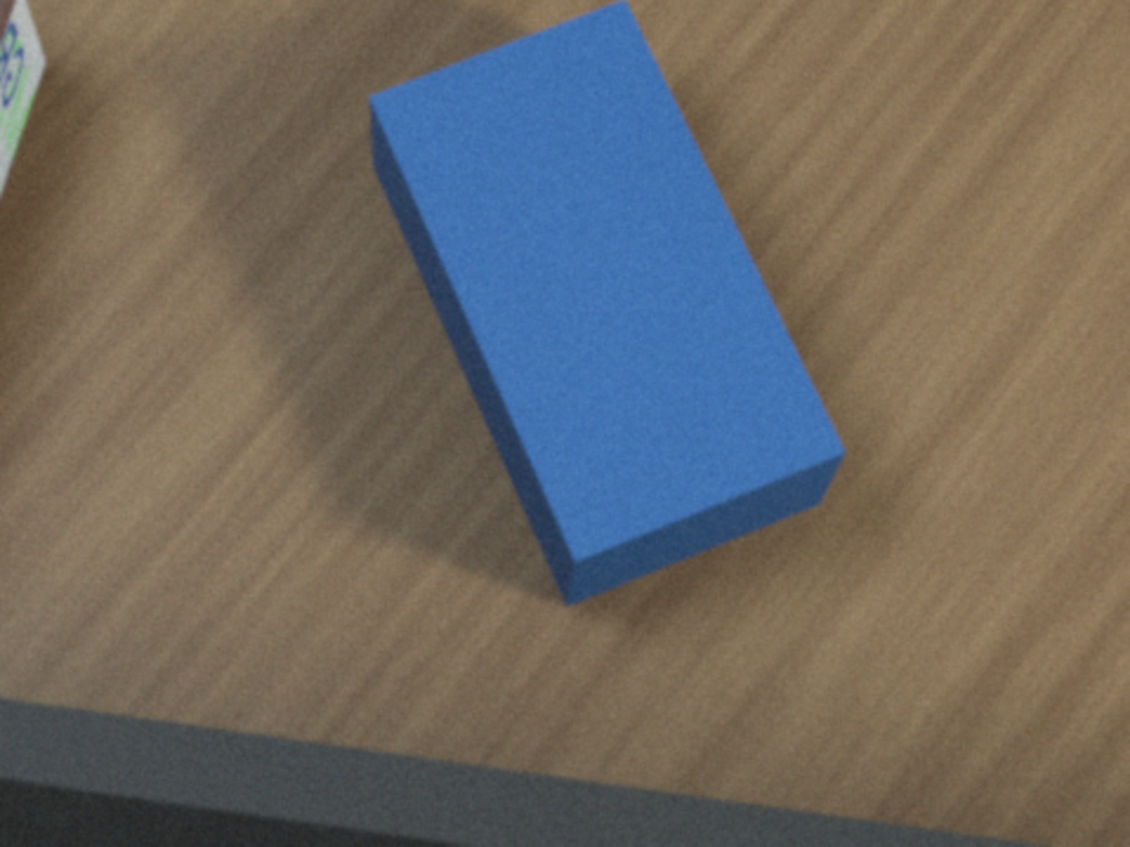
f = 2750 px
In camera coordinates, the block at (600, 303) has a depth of 34.8 centimeters.
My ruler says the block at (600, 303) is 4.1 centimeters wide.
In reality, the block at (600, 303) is 4.1 centimeters wide.
